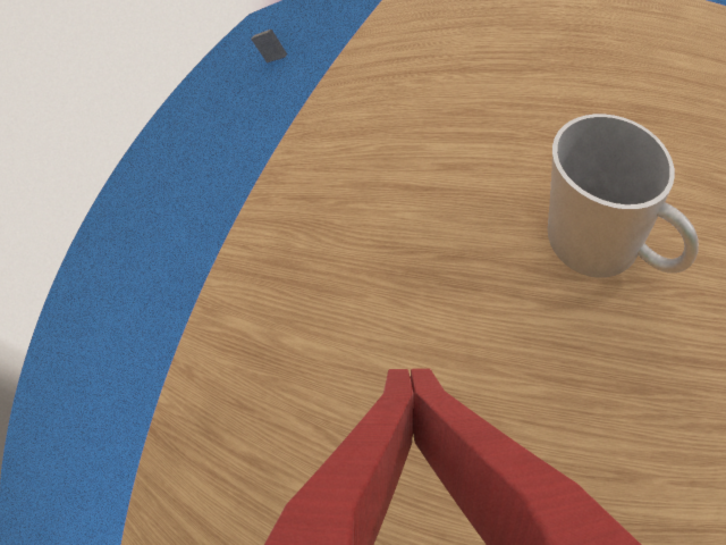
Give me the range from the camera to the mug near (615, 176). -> 21.8 cm
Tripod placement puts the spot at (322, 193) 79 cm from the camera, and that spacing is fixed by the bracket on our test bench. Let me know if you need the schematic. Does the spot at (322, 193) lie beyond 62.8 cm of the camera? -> yep
